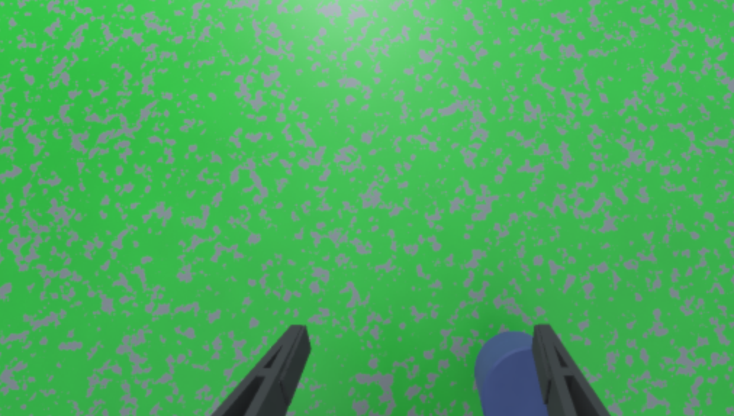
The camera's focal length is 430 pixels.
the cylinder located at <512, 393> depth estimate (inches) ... 5.2
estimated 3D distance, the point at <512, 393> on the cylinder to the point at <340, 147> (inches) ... 5.2
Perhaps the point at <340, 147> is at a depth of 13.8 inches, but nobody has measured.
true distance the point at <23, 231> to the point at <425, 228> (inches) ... 7.2
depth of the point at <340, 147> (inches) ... 8.2
